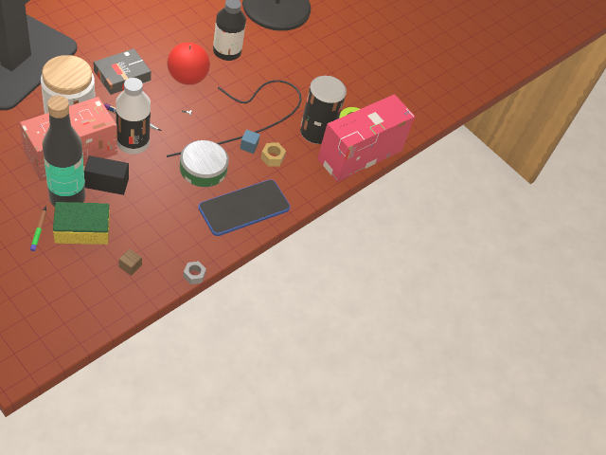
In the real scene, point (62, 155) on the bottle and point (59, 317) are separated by 25 cm, point to point.
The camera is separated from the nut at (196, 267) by 140 cm.
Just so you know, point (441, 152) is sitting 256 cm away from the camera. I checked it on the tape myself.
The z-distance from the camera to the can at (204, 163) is 149 cm.
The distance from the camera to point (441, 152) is 256 cm.
